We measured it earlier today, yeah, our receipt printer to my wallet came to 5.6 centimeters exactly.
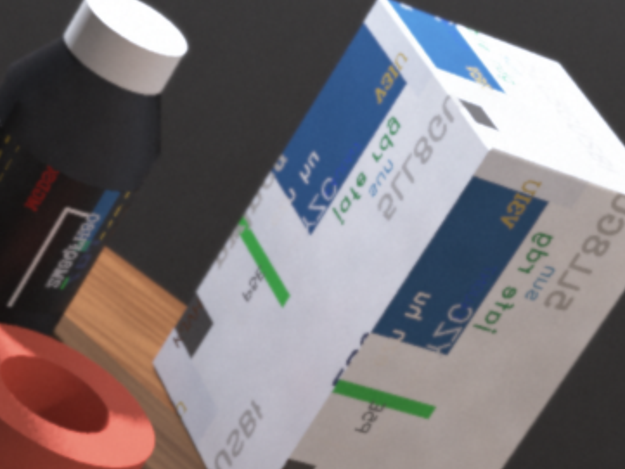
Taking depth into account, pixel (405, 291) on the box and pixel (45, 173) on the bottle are 10.1 centimeters apart.
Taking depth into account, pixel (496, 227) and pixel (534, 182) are 1.6 centimeters apart.
